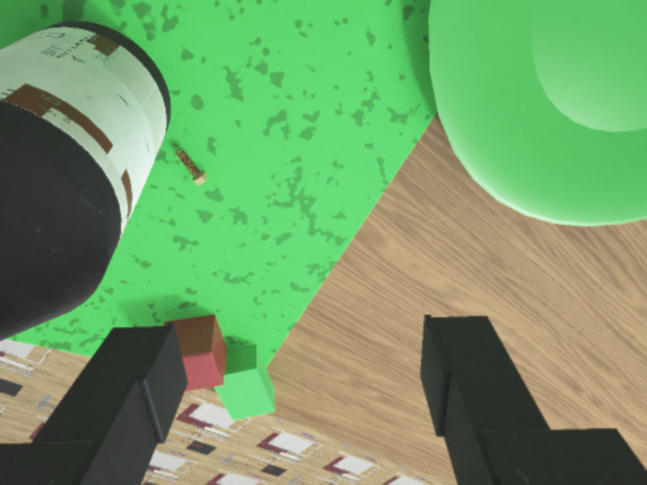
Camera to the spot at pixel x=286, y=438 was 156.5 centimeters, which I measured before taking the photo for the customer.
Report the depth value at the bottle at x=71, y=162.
10.1 centimeters from the camera.
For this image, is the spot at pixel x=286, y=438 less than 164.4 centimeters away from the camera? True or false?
True.
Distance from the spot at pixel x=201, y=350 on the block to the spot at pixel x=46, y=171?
16.5 centimeters
